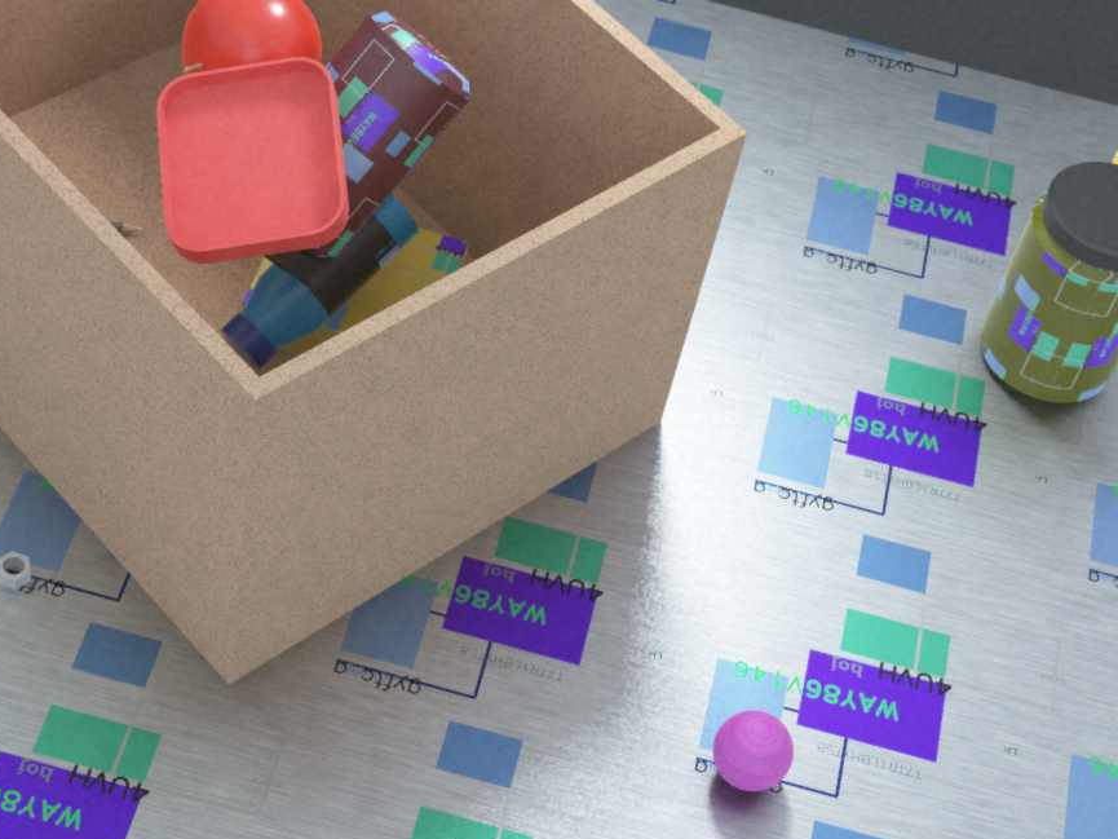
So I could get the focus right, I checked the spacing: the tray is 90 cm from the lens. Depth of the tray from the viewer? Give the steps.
Distance from the camera ~ 90.0 cm (given)
Answer: 90.0 cm
